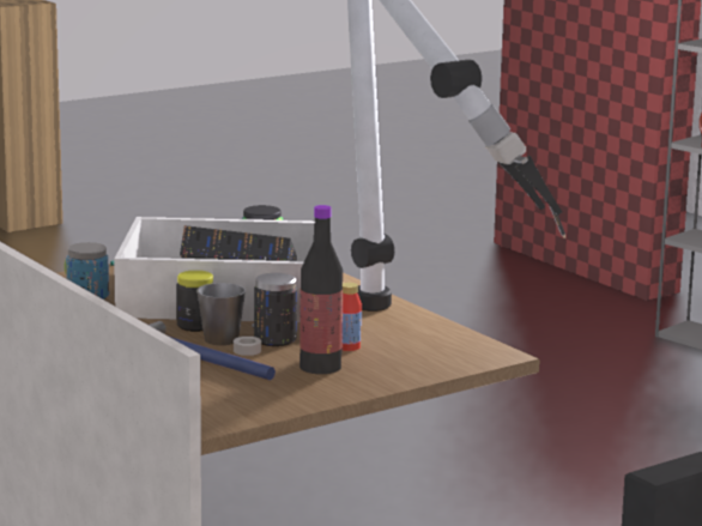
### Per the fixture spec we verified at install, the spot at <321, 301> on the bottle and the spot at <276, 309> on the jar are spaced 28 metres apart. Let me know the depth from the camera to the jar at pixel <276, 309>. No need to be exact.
3.4 metres

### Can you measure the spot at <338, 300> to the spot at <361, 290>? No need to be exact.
0.4 metres

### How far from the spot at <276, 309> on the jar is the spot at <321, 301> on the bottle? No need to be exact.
28 metres can't be right. It looks like about 0.2 metres.

